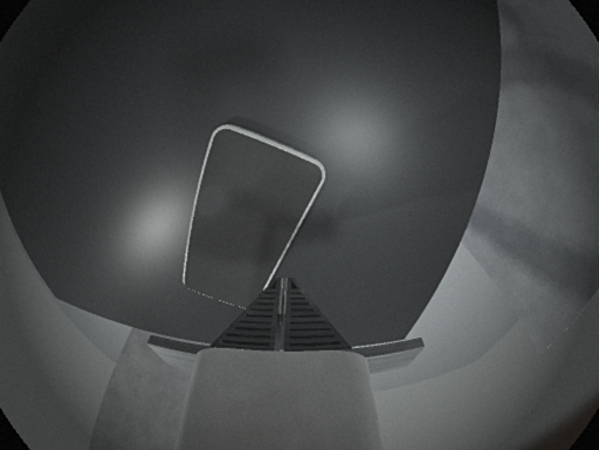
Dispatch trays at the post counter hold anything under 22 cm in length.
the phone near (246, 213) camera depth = 14.5 cm.
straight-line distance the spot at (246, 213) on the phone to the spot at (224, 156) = 4.2 cm.
